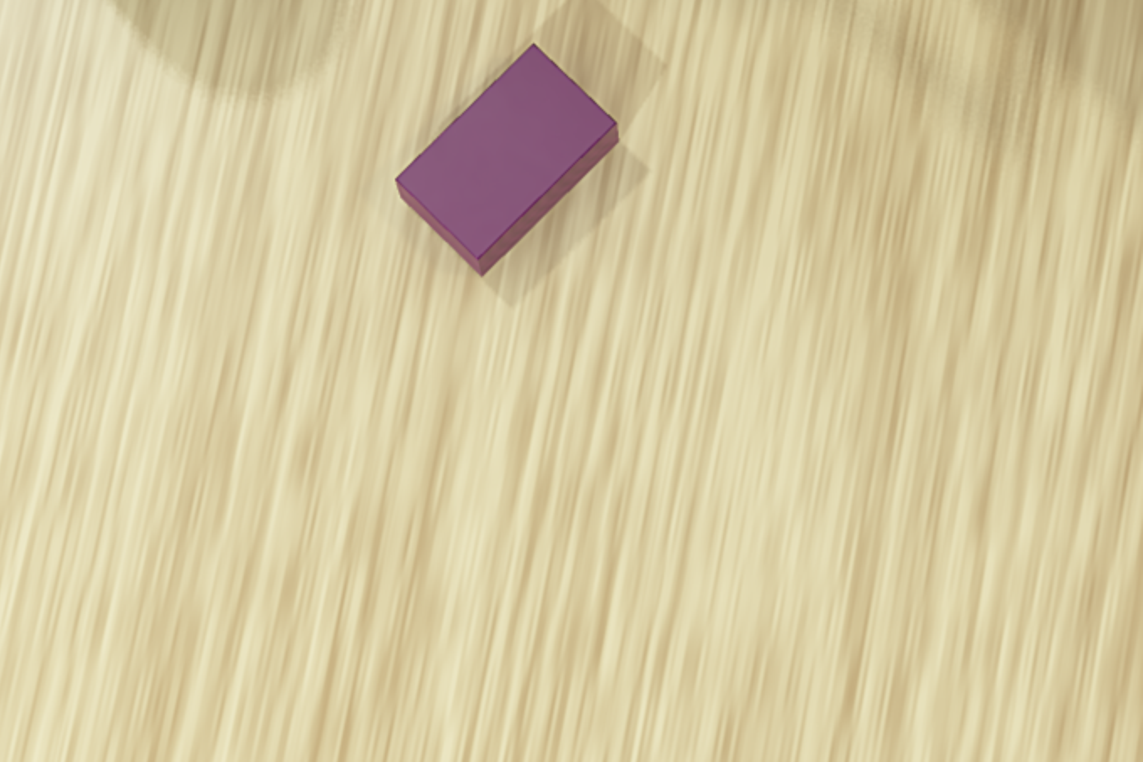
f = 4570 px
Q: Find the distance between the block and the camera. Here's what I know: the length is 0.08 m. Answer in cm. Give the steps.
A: Real span = 8.0 cm (given)
Opposite edges: (436, 230), (579, 88)
Apparent span = √((579 − 436)² + (230 − 88)²) = 202 px
Depth = focal length × real span ÷ apparent span = 4570 × 8.0 ÷ 202 = 181.0 cm
